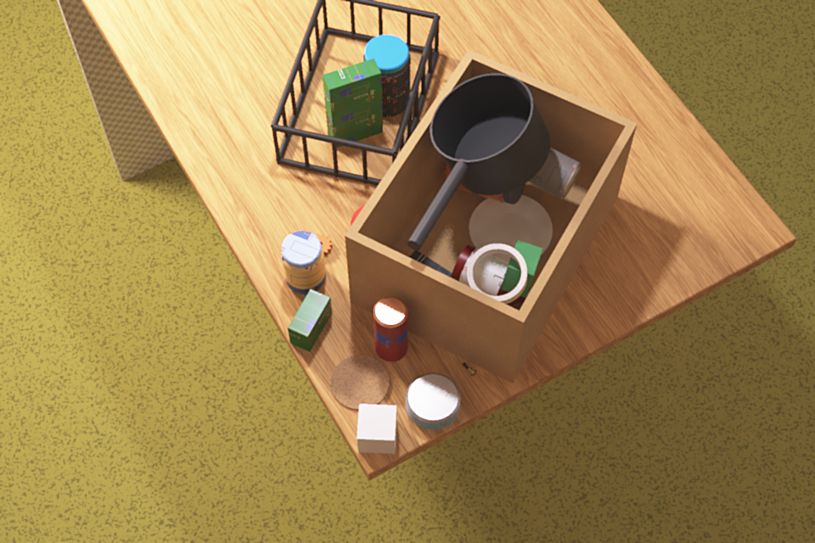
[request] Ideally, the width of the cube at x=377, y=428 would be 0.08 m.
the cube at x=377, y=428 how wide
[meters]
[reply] 0.06 m
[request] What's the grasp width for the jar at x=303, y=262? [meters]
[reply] 0.06 m
